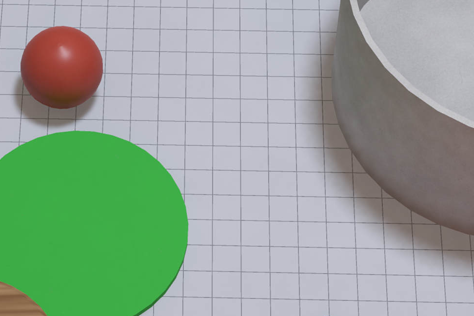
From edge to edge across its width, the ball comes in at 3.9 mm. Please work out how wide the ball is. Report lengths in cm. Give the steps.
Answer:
3.9 mm can't be right, so I'll go by the picture.
Distance ≈ 80.7 cm
Edge pixels: (20, 67), (102, 67)
Size in pixels = 102 − 20 = 82 px
Focal length ≈ 1700 px
Actual size = distance × size in pixels ÷ focal length = 80.7 × 82 ÷ 1700 = 3.9 cm
